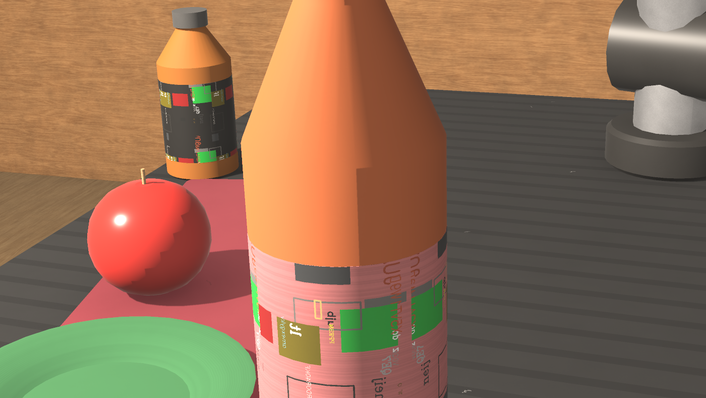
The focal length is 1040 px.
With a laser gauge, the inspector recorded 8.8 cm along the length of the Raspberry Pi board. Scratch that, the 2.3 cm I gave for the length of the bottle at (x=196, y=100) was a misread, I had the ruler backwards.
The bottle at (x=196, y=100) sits 89.4 cm from the camera.
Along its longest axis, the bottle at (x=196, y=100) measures 14.8 cm.
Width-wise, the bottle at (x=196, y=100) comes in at 6.4 cm.
